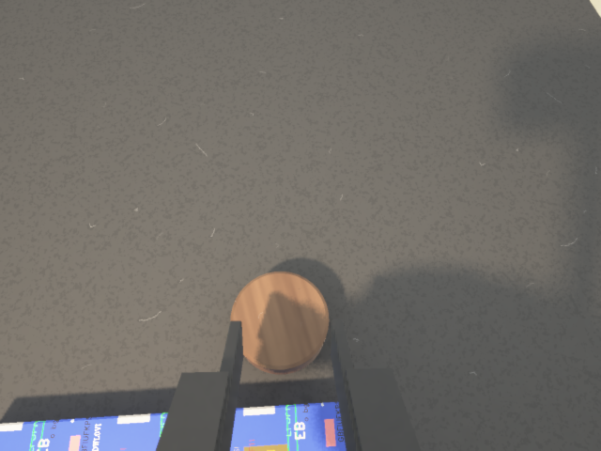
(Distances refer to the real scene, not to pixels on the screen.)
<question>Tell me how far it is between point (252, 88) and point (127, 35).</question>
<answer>Approximately 9.9cm</answer>
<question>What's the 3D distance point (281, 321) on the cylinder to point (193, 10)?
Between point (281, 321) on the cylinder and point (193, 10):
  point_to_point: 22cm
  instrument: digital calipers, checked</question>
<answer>22cm</answer>
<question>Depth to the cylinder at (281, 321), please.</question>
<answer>Approximately 18.1cm</answer>
